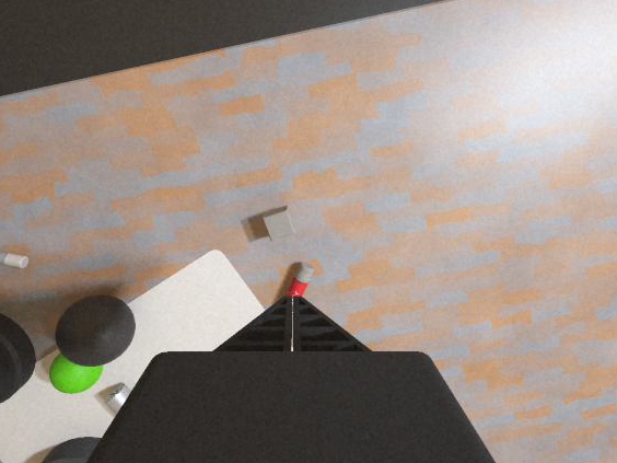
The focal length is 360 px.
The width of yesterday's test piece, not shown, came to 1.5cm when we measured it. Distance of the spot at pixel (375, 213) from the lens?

~30.1cm

